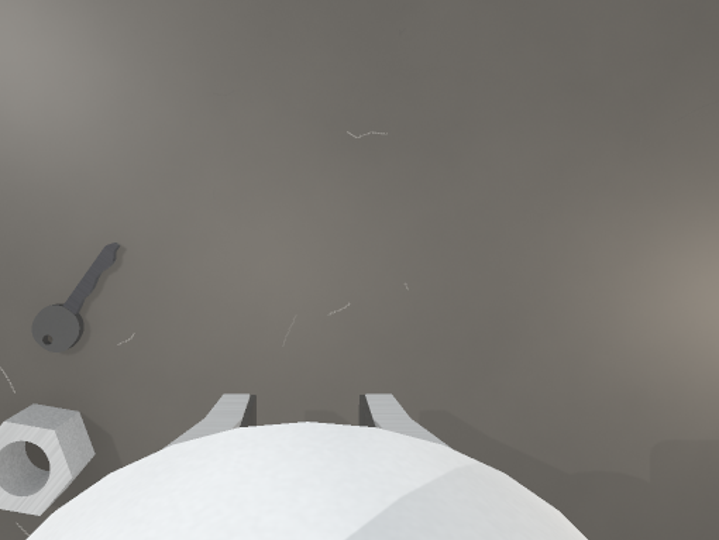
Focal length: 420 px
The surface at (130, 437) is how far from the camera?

approx. 6.5 inches

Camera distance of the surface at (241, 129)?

approx. 6.4 inches

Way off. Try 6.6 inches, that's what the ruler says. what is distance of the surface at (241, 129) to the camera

6.6 inches

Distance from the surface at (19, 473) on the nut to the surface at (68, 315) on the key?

approx. 2.6 inches

